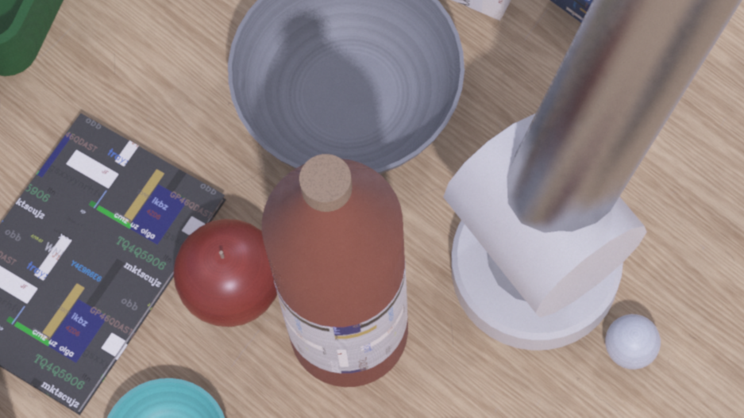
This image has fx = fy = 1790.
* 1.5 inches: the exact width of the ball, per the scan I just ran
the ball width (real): 1.5 inches
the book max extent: 7.5 inches
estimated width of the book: 5.2 inches
